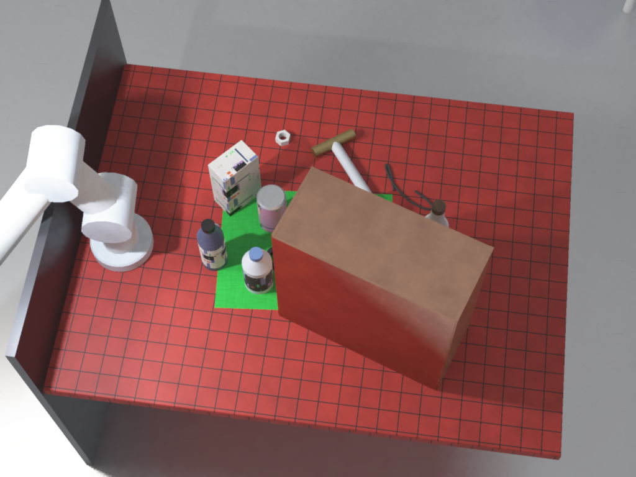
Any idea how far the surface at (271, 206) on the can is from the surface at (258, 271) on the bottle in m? around 0.16 meters
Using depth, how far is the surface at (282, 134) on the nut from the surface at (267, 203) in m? around 0.27 meters
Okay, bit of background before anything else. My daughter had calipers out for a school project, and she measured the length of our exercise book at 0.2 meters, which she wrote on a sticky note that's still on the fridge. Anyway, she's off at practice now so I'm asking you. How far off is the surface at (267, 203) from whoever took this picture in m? around 2.48 meters
